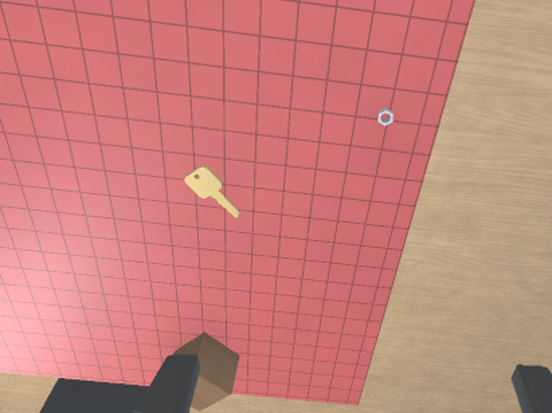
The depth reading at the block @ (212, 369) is 17 inches.
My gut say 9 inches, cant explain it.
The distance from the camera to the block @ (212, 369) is 17 inches.
